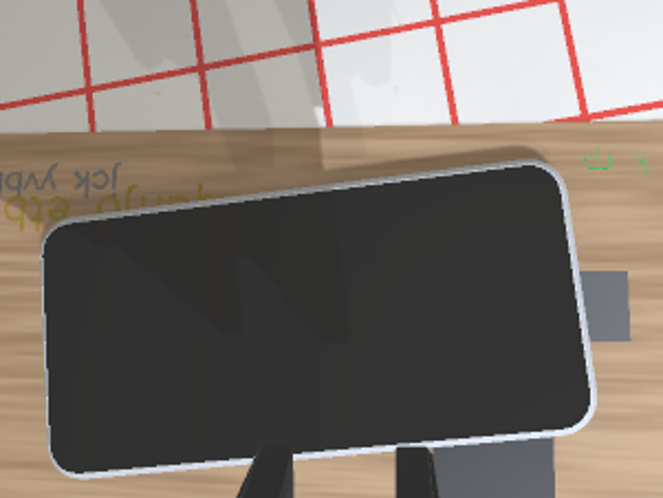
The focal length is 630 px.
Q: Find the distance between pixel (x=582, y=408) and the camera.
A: 160 mm
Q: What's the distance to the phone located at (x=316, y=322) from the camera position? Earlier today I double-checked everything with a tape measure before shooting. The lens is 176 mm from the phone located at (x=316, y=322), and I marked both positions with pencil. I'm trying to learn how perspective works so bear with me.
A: 176 mm
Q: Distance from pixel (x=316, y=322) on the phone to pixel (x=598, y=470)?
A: 86 mm
